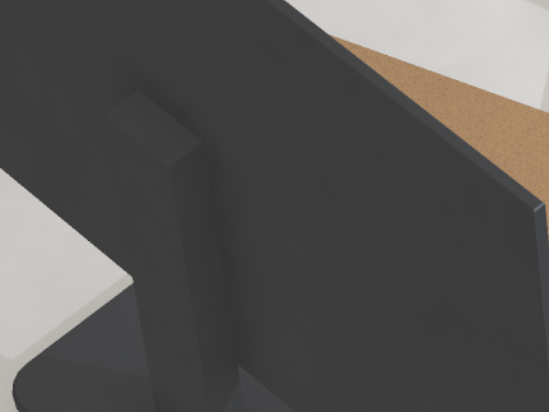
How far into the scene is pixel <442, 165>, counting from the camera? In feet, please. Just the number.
11.1
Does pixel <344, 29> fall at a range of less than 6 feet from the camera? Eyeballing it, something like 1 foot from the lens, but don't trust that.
no
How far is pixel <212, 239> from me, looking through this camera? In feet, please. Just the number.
12.1
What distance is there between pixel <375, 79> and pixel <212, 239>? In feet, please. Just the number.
1
